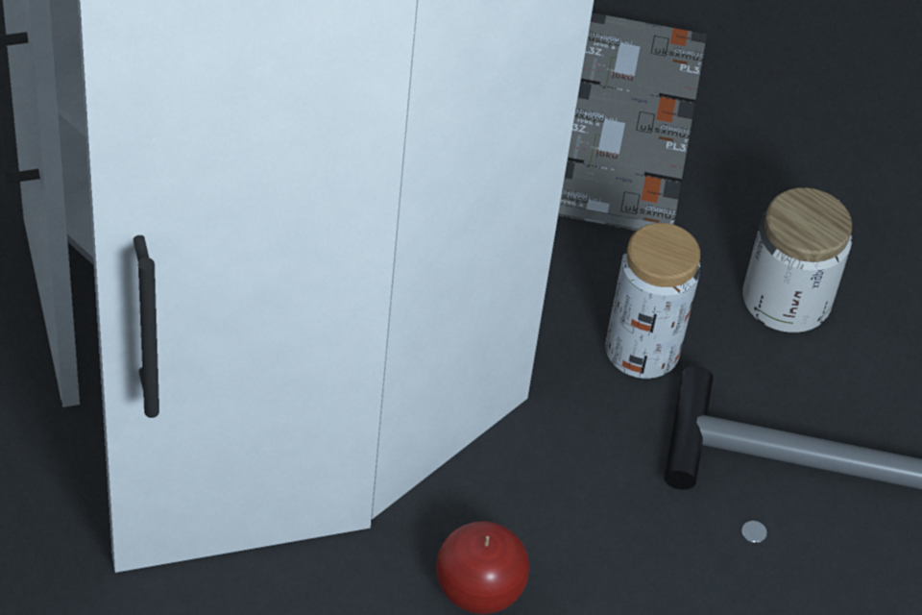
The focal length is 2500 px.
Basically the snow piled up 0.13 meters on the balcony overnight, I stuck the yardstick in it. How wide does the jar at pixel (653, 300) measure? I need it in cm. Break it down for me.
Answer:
Distance from the camera ≈ 206.8 cm
Opposite edges: (616, 293), (690, 308)
Span in the image = √((690 - 616)² + (308 - 293)²) = 76 px
Actual span = distance from the camera × span in the image / focal length = 206.8 × 76 / 2500 = 6.3 cm
